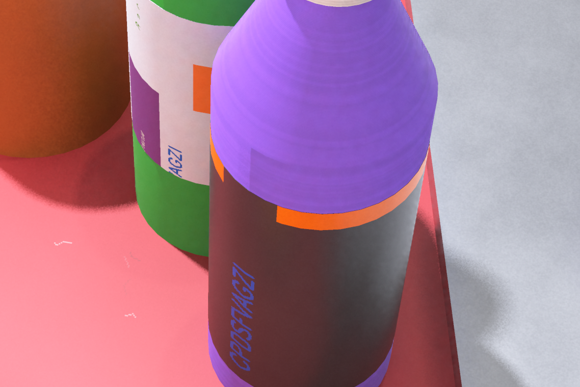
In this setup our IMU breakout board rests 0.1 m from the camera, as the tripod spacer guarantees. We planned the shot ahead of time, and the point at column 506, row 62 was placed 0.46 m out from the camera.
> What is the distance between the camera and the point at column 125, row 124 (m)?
about 0.45 m
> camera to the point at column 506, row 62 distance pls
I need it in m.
0.46 m
